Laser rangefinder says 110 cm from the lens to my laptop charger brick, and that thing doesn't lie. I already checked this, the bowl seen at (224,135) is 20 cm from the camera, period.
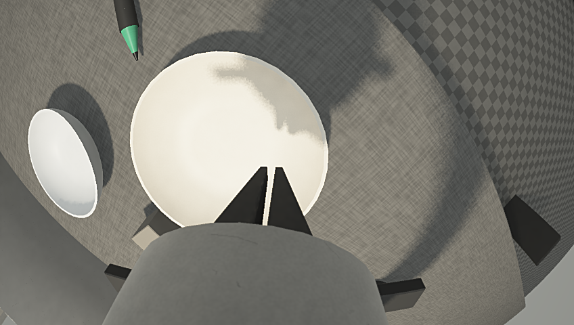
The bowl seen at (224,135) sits 20 cm from the camera.
